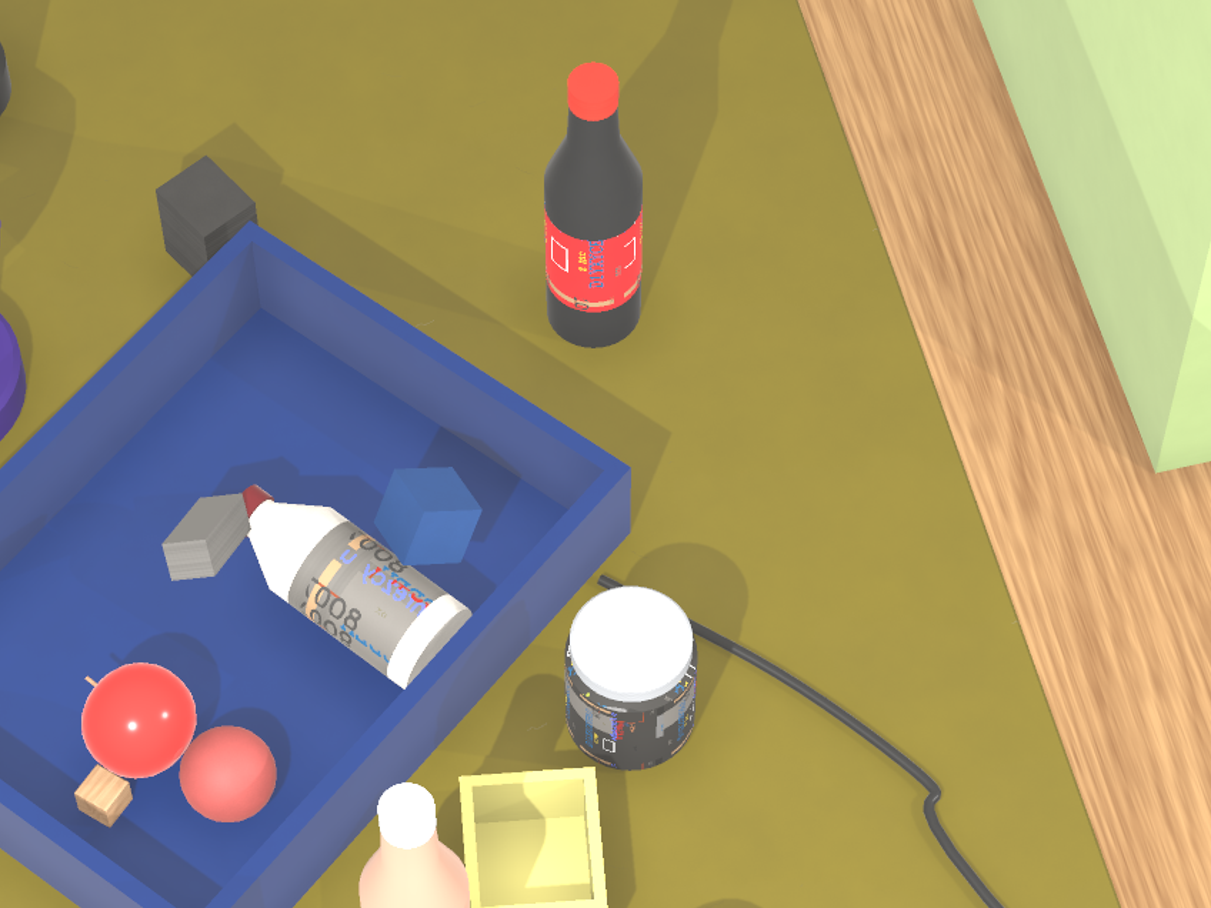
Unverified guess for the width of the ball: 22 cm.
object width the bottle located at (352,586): 6 cm
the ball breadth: 5 cm
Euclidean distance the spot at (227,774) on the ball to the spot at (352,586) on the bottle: 14 cm
